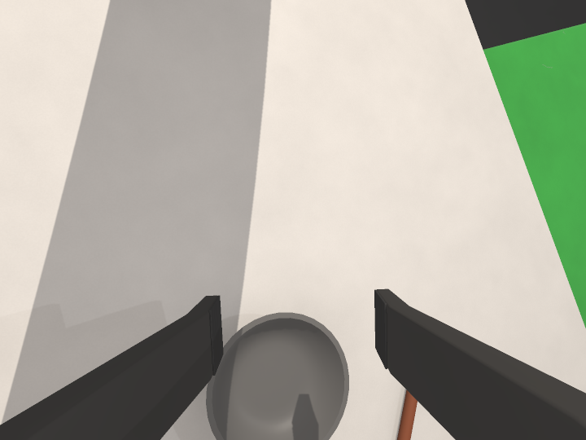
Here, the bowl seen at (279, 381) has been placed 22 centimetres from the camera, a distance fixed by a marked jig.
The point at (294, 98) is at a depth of 24.4 centimetres.
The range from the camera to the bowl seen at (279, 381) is 22 centimetres.
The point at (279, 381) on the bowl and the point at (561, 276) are 24.5 centimetres apart.
